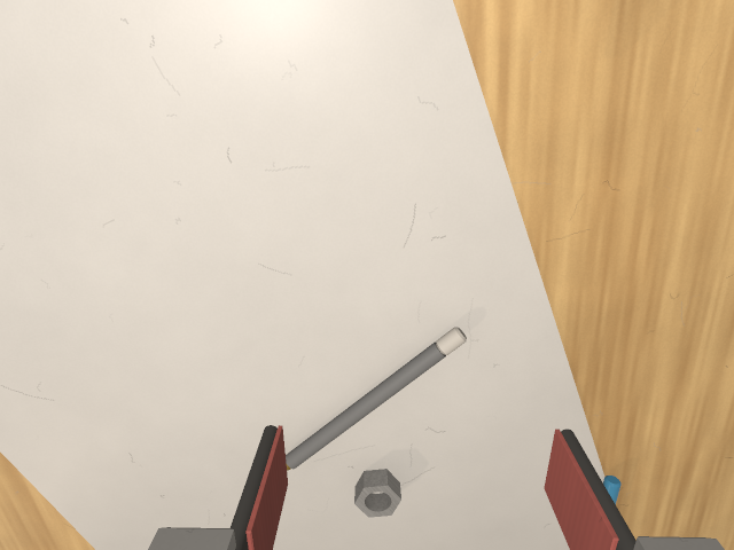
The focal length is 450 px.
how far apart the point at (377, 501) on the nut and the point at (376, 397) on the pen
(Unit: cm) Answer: Approx. 6.3 cm.
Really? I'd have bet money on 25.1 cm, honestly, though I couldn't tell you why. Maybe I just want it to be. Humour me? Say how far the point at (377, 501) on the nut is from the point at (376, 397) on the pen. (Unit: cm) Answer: Approx. 6.3 cm.
